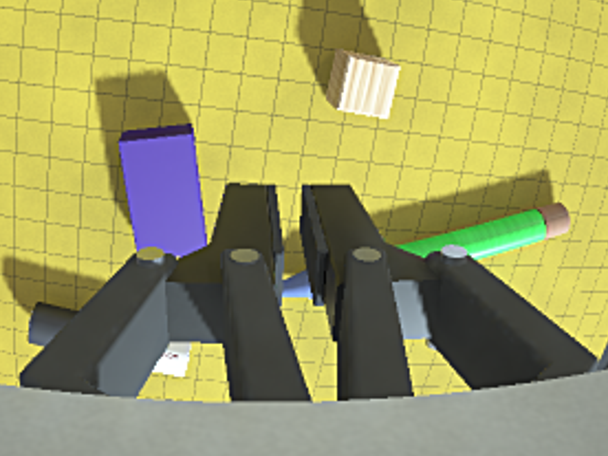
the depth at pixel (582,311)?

About 28.3 cm.

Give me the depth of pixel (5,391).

About 4 cm.

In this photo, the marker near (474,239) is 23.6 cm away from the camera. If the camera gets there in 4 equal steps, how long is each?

5.9 cm.

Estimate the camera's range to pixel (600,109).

About 23.8 cm.

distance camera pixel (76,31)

About 18.8 cm.

